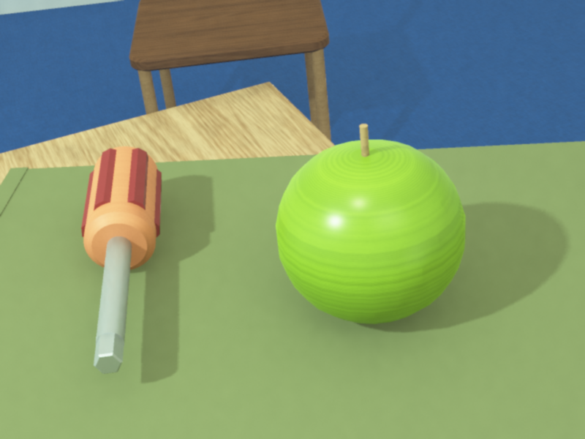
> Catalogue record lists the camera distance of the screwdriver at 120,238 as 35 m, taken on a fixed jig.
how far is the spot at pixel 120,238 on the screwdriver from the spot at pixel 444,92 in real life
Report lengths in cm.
260.9 centimeters.
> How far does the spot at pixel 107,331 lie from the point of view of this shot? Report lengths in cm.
30.6 centimeters.
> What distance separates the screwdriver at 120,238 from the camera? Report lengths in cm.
About 35 centimeters, going by the photo. Is 35 m a typo?
